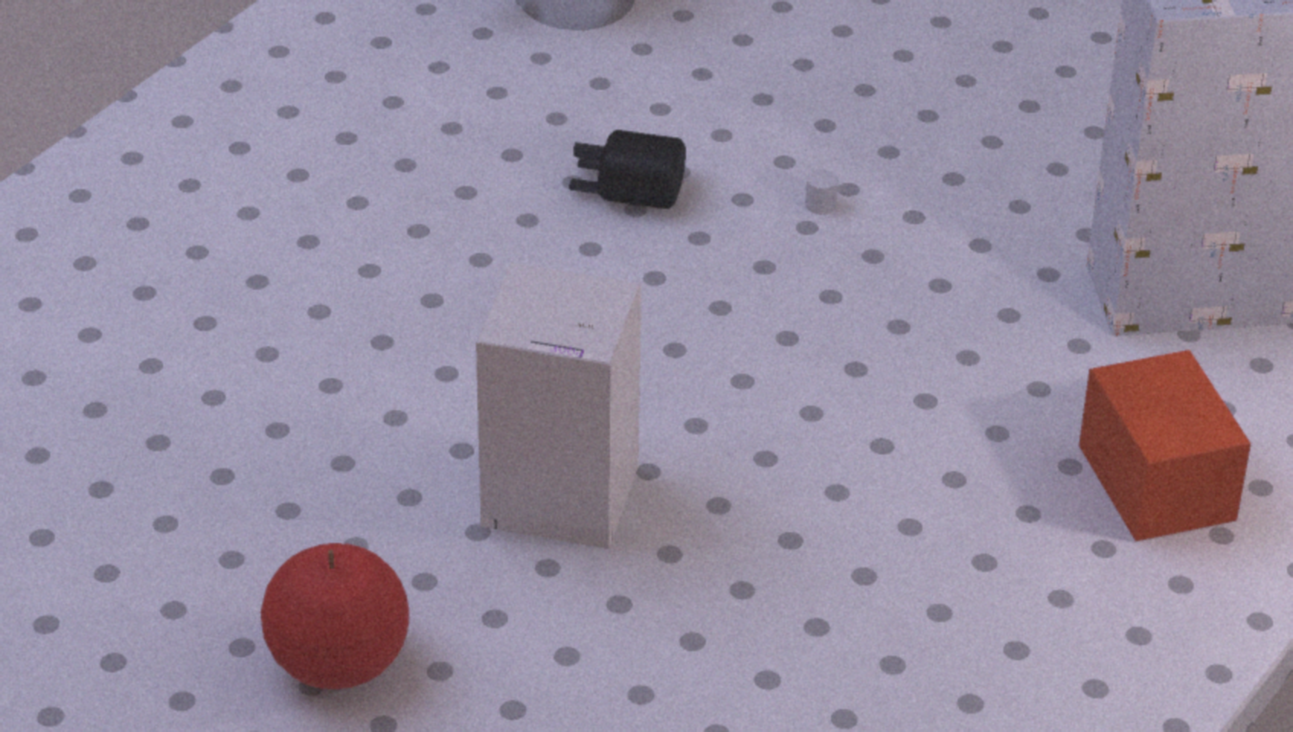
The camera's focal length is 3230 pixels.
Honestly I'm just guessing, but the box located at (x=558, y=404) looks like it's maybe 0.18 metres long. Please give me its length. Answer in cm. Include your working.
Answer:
Distance from the camera ≈ 163.8 cm
Edge pixels: (554, 539), (560, 271)
Size in the image = √((560 - 554)² + (539 - 271)²) = 268 px
True size = distance from the camera × size in the image / focal length = 163.8 × 268 / 3230 = 13.6 cm
